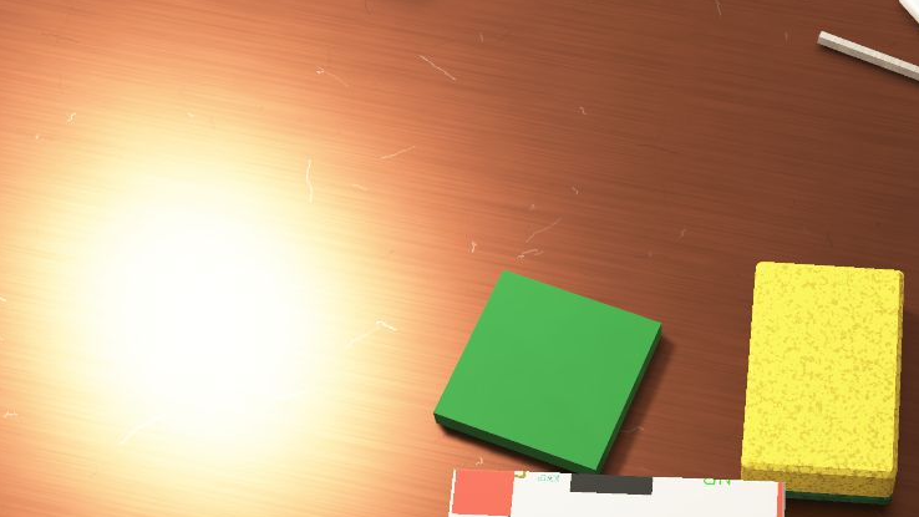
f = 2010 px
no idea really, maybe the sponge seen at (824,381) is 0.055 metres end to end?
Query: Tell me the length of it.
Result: 0.094 metres
